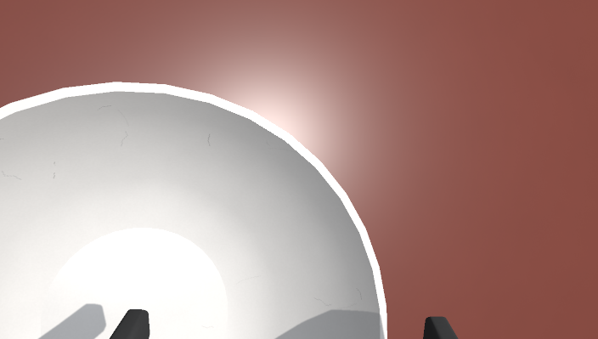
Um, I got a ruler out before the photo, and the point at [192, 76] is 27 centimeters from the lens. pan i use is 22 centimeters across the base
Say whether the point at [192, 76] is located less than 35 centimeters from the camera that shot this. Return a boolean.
True
